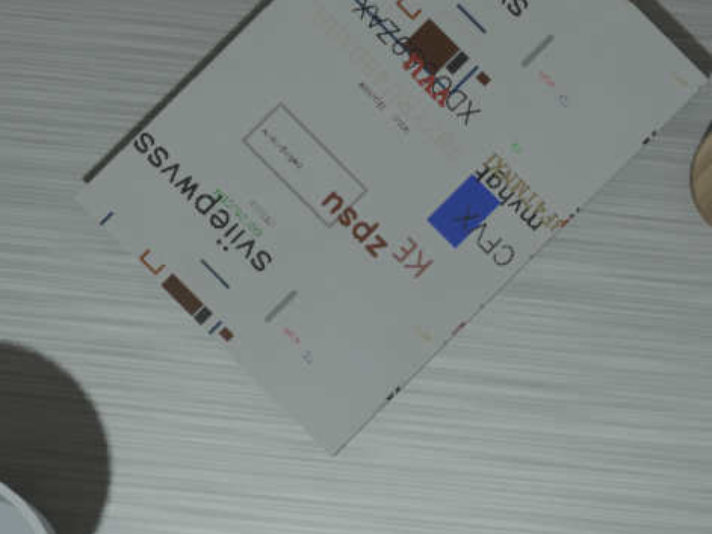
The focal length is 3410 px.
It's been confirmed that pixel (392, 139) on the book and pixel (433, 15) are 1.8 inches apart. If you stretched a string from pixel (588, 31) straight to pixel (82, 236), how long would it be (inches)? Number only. 7.6
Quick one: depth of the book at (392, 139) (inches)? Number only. 46.8
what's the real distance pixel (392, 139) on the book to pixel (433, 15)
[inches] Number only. 1.8
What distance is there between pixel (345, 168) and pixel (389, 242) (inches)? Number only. 1.2
